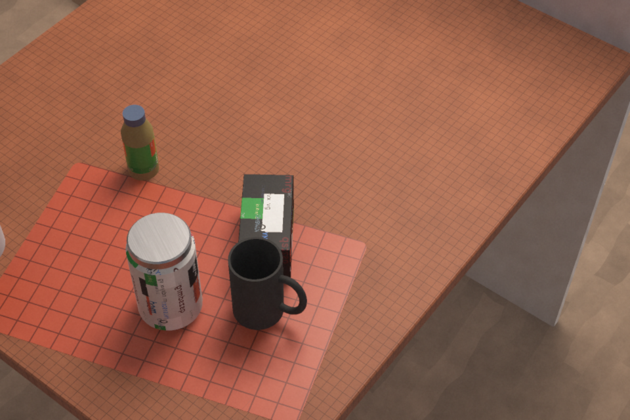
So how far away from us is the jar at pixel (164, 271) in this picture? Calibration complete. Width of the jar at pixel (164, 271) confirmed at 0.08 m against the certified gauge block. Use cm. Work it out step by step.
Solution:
Physical span = 8.0 cm (as stated)
Endpoints: (131, 277), (198, 265)
Span in the image = √((198 - 131)² + (277 - 265)²) = 68 px
Focal length ≈ 1080 px
Distance = focal length × physical span / span in the image = 1080 × 8.0 / 68 = 127.1 cm
